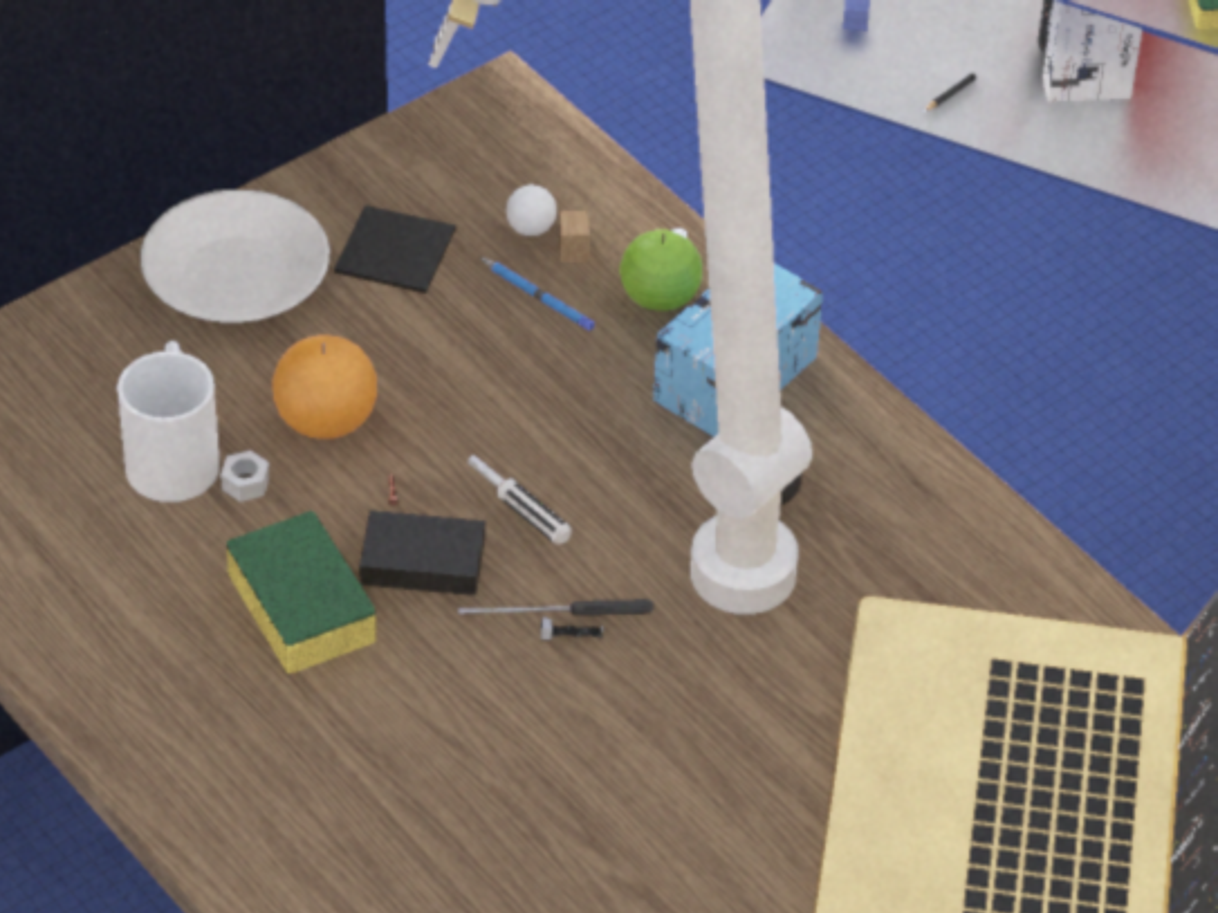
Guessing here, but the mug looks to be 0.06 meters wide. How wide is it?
0.07 meters

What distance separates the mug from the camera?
2.94 meters

